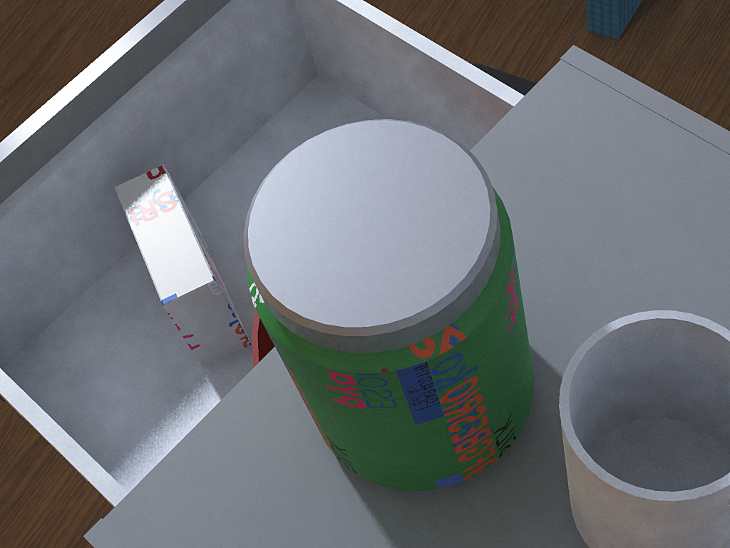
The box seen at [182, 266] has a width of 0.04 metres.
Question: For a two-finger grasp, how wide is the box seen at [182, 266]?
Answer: 0.04 metres

